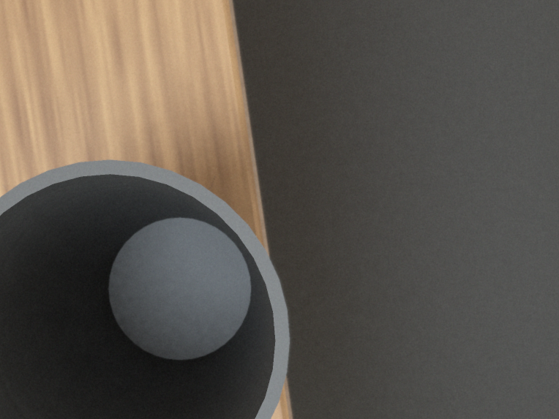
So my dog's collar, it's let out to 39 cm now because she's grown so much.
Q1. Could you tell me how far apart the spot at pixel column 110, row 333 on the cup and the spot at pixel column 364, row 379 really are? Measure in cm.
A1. 75.1 cm.

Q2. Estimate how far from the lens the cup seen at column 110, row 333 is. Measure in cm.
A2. 28.1 cm.

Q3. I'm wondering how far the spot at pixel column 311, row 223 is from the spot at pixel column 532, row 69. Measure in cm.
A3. 30.1 cm.

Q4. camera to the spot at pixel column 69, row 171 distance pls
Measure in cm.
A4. 18.6 cm.

